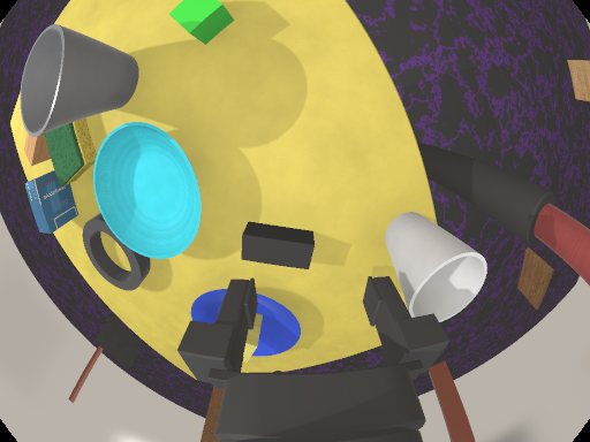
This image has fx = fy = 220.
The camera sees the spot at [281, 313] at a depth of 24.2 cm.
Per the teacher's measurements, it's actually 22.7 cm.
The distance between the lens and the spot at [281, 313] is 22.7 cm.
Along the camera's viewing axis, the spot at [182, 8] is 8.8 cm out.
